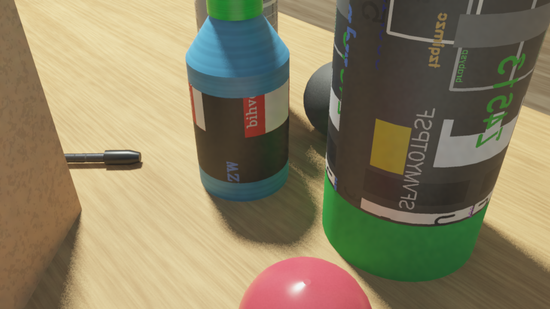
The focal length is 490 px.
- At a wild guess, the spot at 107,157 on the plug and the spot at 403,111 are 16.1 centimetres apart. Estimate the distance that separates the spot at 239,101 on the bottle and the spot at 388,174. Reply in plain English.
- The vector from the spot at 239,101 on the bottle to the spot at 388,174 has a length of 9.1 centimetres.
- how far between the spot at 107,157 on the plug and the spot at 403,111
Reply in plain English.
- The direct distance between the spot at 107,157 on the plug and the spot at 403,111 works out to 21.2 centimetres.
